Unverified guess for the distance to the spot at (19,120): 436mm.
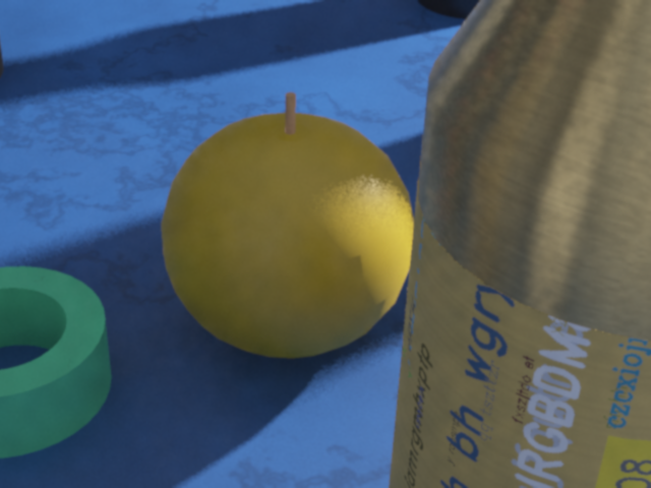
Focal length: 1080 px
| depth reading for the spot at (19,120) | 388mm |
